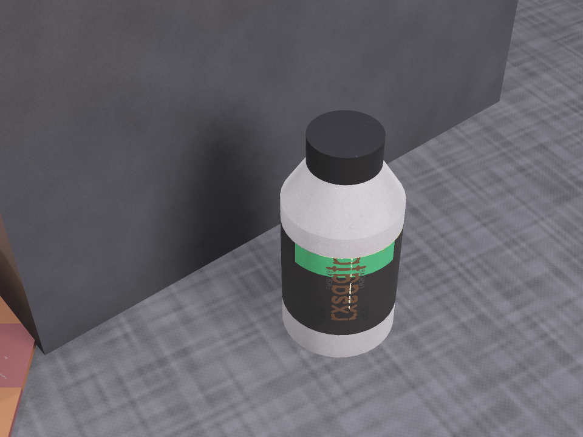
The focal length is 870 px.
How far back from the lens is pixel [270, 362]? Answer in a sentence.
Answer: The z-distance from the camera to pixel [270, 362] is 378 millimetres.
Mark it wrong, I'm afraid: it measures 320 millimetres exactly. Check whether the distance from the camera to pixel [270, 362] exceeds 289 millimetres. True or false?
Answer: true
